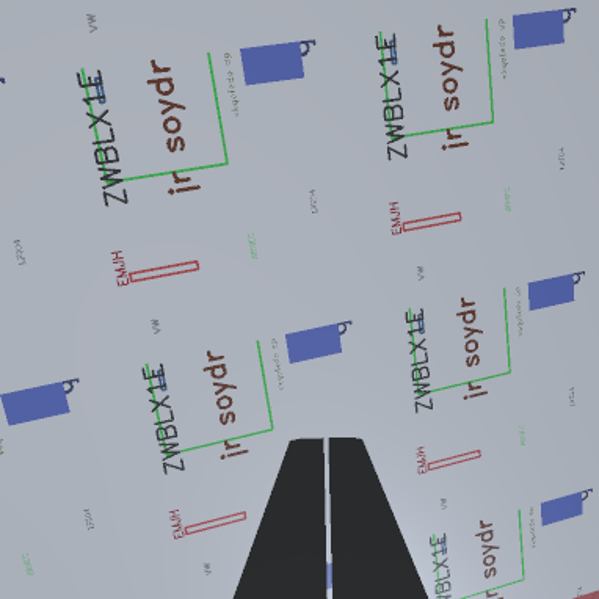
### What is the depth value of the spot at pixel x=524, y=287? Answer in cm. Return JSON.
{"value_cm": 19.6}

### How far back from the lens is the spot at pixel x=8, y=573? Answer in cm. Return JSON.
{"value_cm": 18}

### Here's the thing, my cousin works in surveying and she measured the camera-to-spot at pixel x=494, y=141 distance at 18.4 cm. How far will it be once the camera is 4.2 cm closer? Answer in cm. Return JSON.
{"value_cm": 14.2}

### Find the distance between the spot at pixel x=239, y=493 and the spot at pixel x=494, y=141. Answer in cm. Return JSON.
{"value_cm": 11.5}

